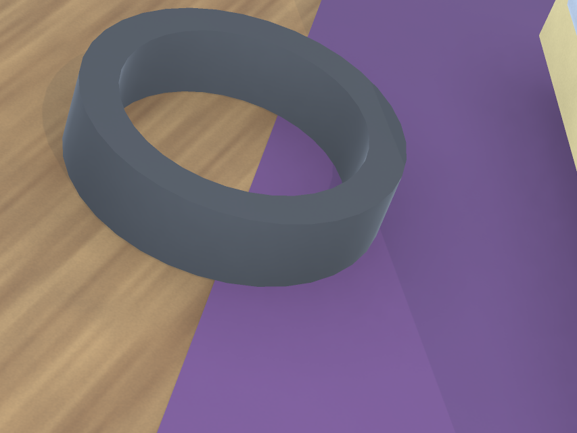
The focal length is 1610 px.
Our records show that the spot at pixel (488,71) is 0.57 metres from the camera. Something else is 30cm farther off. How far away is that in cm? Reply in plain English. That comes to 87cm.
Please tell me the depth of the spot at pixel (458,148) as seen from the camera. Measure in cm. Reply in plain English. Depth: 52.9cm.
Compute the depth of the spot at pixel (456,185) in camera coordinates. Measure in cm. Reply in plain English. 51.3cm.
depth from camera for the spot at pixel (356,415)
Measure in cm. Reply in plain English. The depth is 42.3cm.
